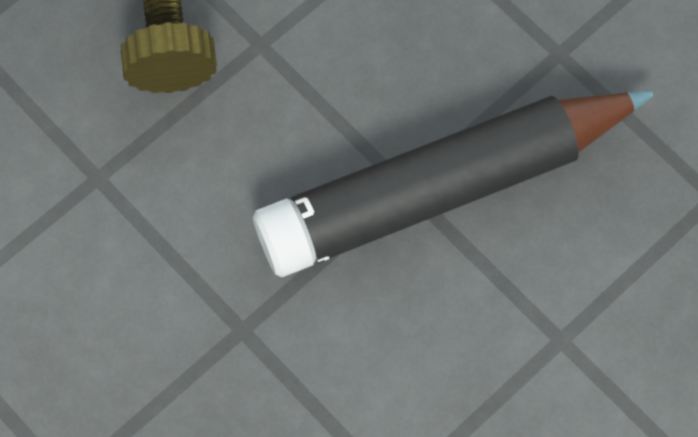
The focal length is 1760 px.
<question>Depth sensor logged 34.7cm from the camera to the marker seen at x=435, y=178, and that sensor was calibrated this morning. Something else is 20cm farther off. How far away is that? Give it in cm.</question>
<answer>54.7</answer>
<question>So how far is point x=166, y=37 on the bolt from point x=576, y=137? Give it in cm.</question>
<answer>8.5</answer>
